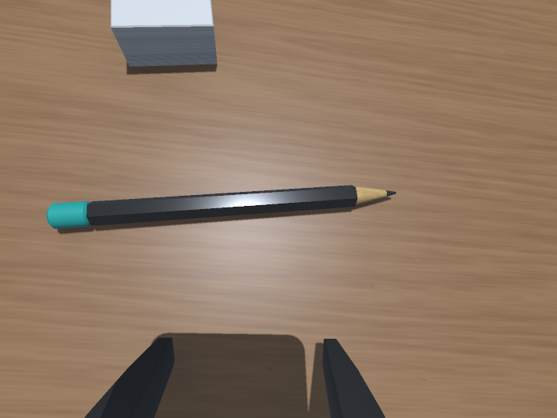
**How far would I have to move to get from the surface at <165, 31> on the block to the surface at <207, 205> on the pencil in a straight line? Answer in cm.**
7.3 cm

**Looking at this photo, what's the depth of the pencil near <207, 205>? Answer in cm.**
12.2 cm

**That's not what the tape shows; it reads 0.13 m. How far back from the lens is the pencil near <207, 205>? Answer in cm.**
13 cm

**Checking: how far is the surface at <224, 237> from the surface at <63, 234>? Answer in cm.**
6.5 cm

